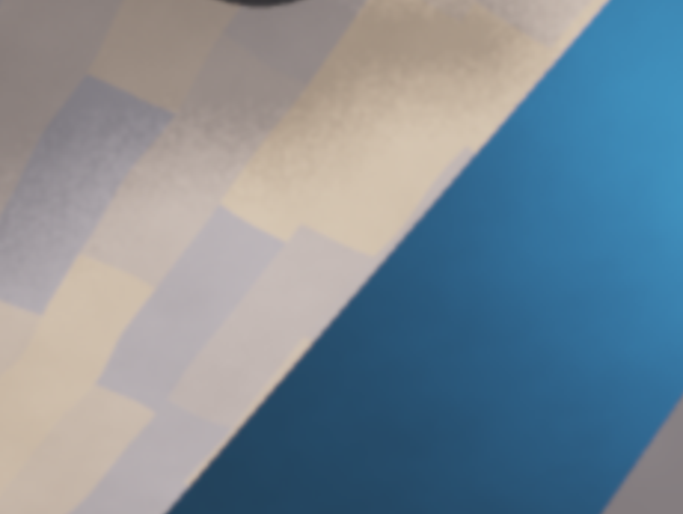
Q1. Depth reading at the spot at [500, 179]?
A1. about 12.2 inches

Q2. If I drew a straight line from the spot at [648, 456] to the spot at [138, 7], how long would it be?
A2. about 56.4 inches

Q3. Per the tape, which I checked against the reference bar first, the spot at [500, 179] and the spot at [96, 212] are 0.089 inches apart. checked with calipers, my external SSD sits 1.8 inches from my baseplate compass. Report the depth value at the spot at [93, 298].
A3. about 12.9 inches

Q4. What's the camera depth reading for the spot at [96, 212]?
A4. about 12.1 inches

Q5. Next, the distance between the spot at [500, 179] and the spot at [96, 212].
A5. About 4.6 inches, going by the photo. Is 0.089 inches a typo?

